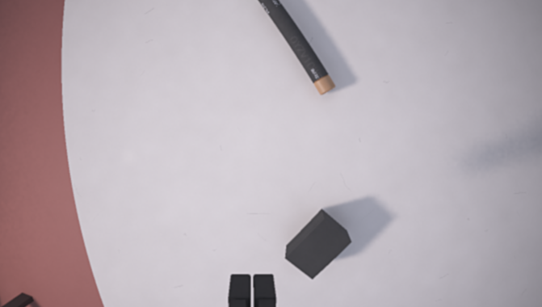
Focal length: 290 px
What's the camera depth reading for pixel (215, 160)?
approx. 9.7 inches
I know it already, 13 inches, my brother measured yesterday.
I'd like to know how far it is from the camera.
13 inches
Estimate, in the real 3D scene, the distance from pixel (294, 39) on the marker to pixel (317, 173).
approx. 5.9 inches
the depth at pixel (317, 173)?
approx. 12.7 inches
